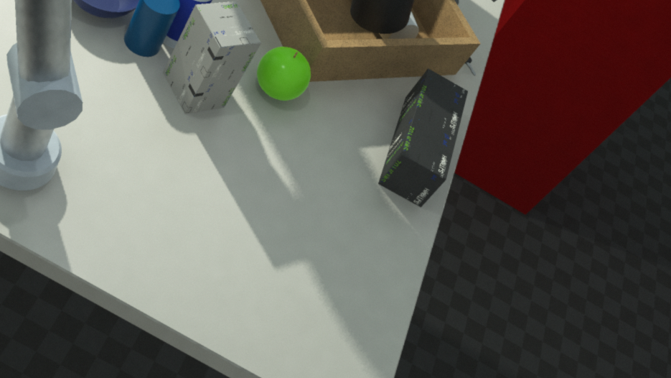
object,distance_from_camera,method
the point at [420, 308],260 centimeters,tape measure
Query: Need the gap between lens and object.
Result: 260 centimeters
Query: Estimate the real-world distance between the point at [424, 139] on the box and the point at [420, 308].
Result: 128 centimeters
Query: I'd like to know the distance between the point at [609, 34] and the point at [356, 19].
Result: 122 centimeters
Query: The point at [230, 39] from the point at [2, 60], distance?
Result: 29 centimeters
